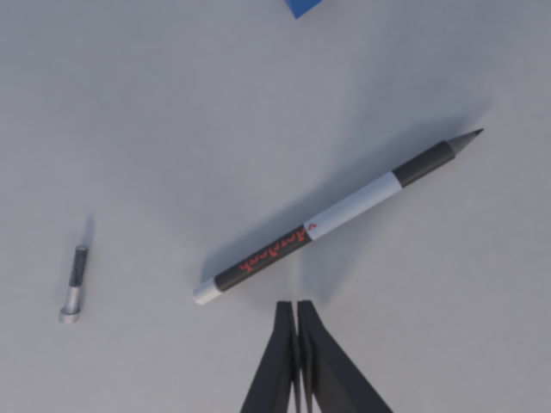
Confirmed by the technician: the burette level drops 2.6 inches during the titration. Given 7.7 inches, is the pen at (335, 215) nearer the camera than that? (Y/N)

Y.

